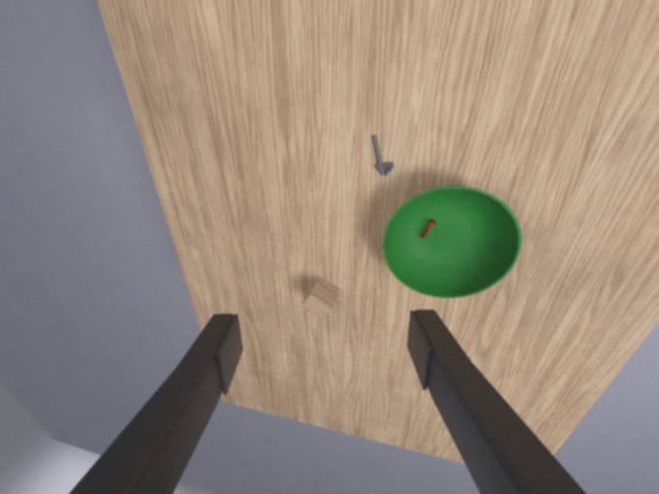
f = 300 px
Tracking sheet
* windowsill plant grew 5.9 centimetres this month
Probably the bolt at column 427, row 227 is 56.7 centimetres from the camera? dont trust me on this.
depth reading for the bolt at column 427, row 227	38.8 centimetres.
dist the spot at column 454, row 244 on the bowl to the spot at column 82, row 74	178.3 centimetres.
